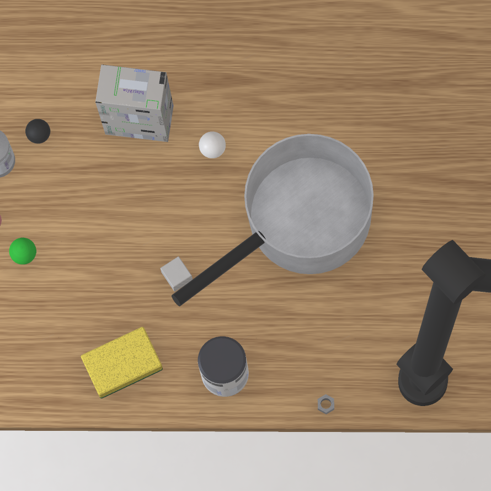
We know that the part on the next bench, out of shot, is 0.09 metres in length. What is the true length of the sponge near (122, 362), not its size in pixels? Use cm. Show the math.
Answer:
Distance ≈ 418.0 cm
Endpoints: (90, 377), (153, 347)
Apparent size = sqrt((153 - 90)^2 + (377 - 347)^2) = 70 px
Focal length ≈ 2690 px
Actual size = distance * apparent size / focal length = 418.0 * 70 / 2690 = 10.9 cm
